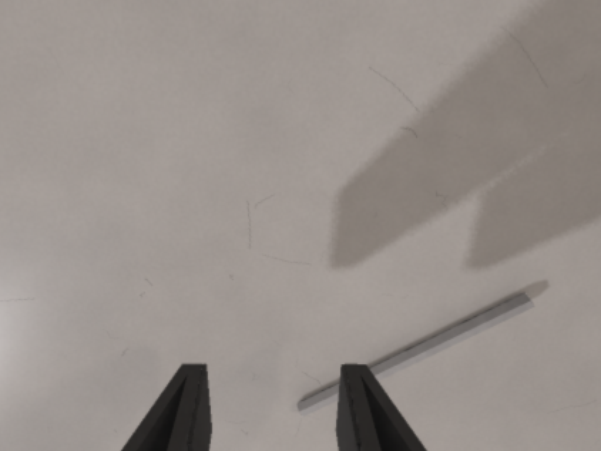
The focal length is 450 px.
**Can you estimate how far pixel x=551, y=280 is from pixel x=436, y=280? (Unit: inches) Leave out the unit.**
1.1

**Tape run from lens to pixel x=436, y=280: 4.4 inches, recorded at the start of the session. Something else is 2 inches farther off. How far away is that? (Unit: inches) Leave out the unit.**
6.4

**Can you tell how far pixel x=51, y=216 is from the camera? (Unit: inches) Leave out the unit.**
3.9

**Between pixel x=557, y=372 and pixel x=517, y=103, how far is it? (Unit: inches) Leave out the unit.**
2.9

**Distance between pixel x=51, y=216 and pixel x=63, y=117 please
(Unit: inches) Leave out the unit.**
0.9

